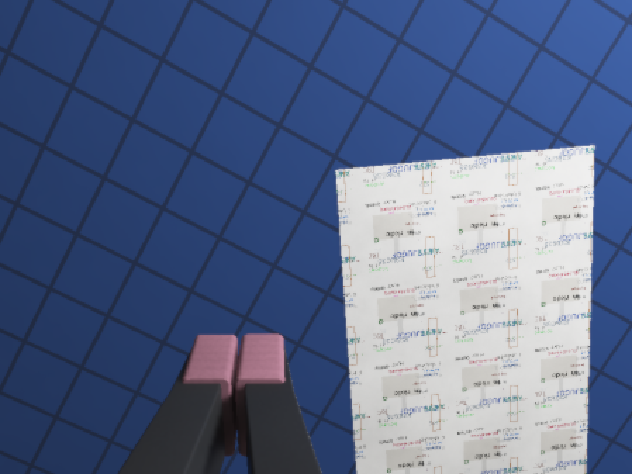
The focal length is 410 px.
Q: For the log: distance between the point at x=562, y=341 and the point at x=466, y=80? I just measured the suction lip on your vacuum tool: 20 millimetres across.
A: 237 millimetres
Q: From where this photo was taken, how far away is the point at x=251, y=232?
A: 327 millimetres
